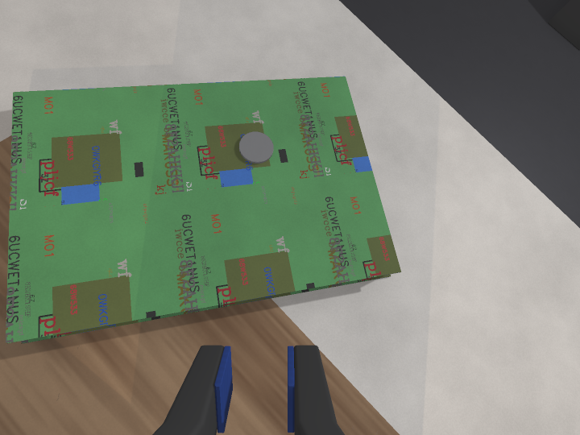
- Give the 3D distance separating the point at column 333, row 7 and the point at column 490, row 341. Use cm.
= 25.6
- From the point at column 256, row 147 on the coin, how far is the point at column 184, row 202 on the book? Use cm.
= 5.1
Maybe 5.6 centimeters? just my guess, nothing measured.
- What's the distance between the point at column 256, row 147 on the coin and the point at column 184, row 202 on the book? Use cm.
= 5.1
